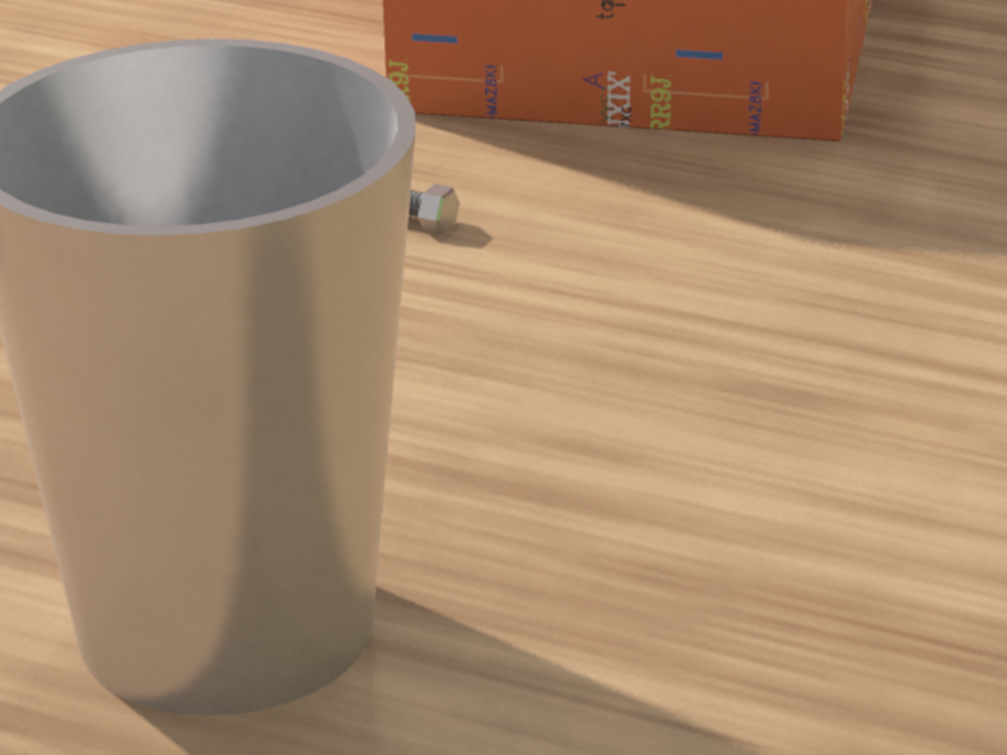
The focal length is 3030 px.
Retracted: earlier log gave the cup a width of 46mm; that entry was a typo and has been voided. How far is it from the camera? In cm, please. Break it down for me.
True size ~ 6.4 cm
Endpoints: (22, 420), (397, 326)
Apparent size = sqrt((397 - 22)**2 + (420 - 326)**2) = 387 px
Distance = focal length * true size / apparent size = 3030 * 6.4 / 387 = 50.1 cm
